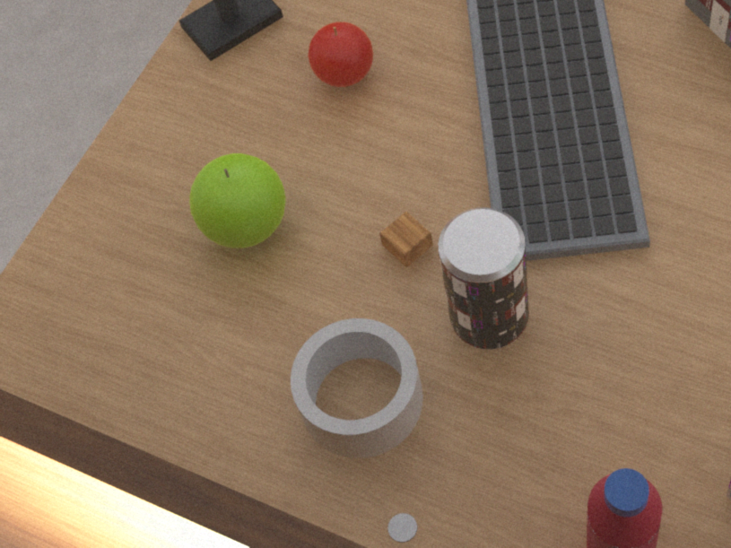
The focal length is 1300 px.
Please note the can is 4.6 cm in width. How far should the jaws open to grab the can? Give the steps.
Physical size = 4.6 cm (from the question)
So the width is 4.6 cm.
